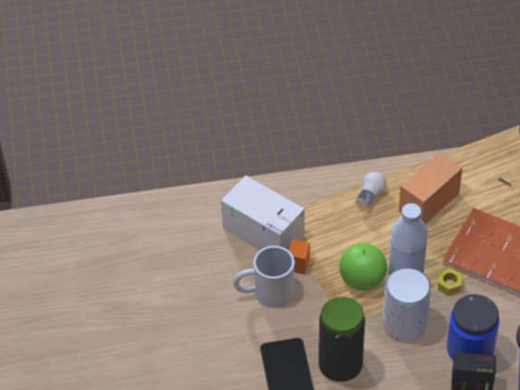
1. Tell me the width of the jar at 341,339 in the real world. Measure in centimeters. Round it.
Around 7 centimeters
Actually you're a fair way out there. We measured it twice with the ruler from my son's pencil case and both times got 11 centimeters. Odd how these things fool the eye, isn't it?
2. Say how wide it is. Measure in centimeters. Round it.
11 centimeters
